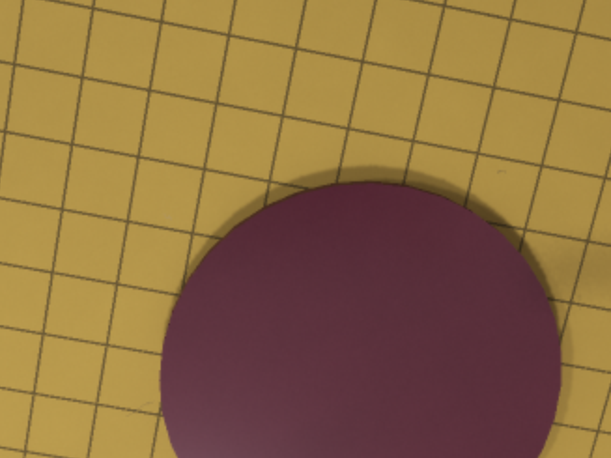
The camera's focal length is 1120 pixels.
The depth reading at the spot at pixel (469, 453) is 11 inches.
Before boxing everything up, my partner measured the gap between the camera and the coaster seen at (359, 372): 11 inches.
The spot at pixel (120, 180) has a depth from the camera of 11 inches.
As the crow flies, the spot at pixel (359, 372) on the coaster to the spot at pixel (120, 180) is 3 inches.
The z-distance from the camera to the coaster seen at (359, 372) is 11 inches.
